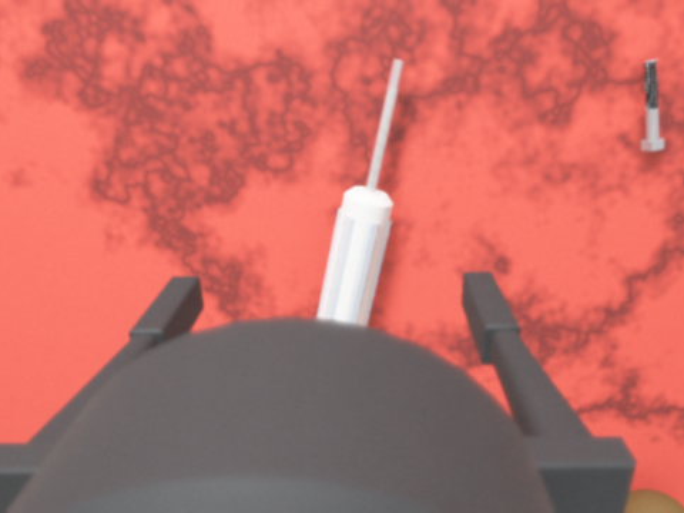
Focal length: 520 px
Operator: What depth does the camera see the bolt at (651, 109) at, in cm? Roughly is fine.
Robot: About 20cm.
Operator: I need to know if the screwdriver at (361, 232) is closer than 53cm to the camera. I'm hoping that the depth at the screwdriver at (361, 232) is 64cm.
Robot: yes
